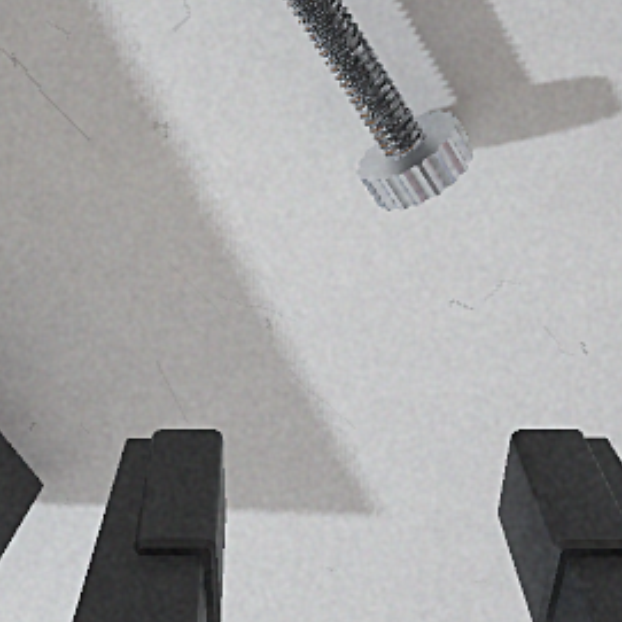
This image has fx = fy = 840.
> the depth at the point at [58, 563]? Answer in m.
0.248 m
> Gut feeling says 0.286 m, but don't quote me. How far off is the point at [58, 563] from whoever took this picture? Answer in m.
0.248 m
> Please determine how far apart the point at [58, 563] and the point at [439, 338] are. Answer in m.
0.159 m
